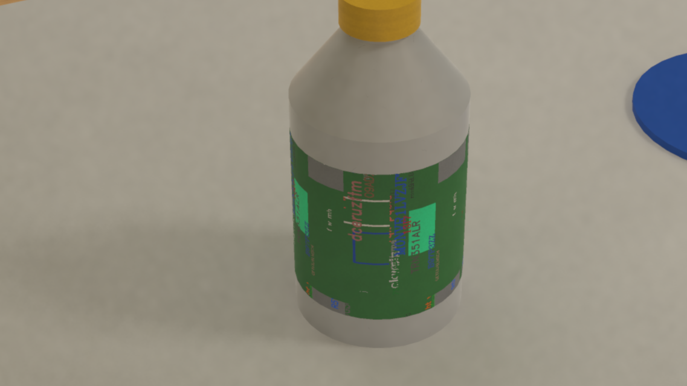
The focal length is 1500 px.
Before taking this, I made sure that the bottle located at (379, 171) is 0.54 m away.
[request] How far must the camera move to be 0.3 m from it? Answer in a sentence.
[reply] It works out to 0.24 m.
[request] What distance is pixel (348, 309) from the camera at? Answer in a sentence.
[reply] It's 0.582 m away.
